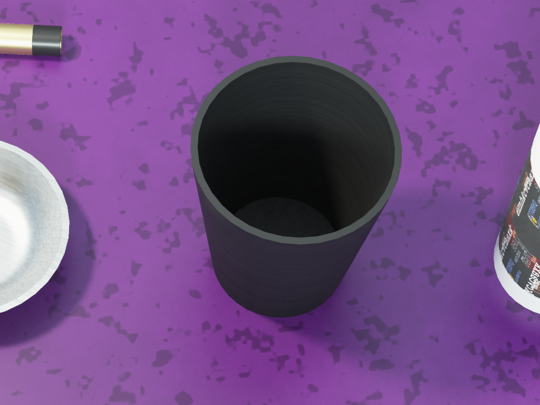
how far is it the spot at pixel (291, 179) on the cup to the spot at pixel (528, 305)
12.1 cm
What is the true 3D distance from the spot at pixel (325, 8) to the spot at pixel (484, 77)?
8.3 cm
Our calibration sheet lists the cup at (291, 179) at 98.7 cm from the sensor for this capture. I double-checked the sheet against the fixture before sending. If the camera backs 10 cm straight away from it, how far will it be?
108.7 cm
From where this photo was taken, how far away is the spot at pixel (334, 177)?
97.1 cm
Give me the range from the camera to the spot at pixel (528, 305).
98.5 cm
